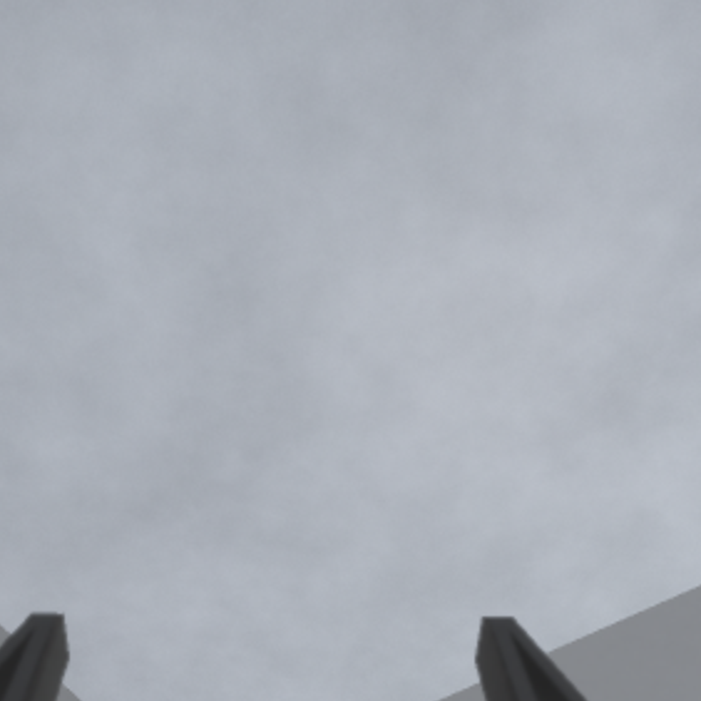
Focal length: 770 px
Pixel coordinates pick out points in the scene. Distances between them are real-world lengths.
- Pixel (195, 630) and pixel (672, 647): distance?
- 1604 millimeters
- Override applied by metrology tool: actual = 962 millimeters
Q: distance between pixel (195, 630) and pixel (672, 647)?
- 962 millimeters
